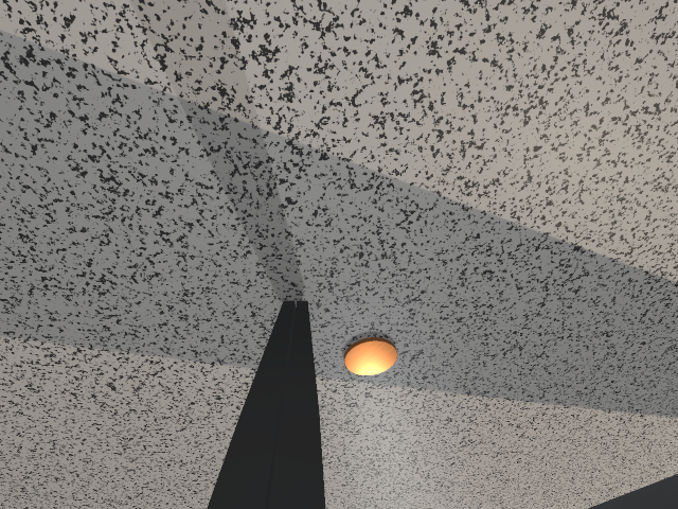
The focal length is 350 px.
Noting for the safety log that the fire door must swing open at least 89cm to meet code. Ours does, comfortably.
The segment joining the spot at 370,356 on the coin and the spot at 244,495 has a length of 8.9cm.
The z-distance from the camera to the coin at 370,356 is 14.7cm.
